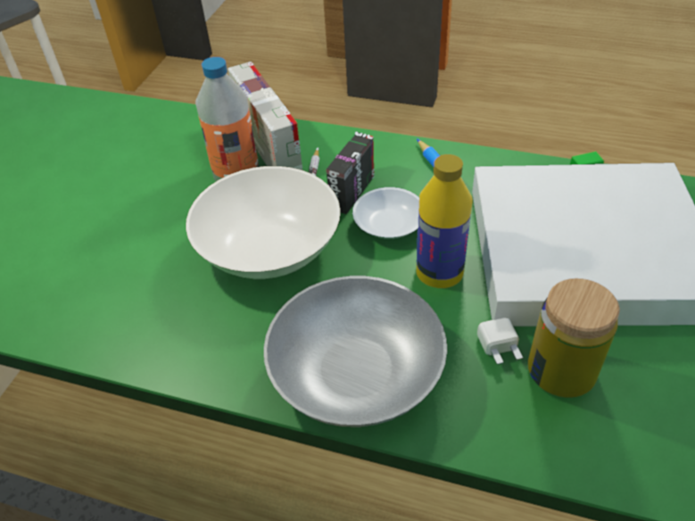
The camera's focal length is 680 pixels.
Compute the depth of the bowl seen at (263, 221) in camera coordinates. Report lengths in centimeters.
90 cm
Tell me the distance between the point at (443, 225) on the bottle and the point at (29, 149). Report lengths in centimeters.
68 cm
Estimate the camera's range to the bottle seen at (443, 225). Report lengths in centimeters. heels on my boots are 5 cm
74 cm
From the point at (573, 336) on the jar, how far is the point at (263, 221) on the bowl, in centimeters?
43 cm
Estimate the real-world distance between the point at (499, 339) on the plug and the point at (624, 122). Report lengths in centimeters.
173 cm
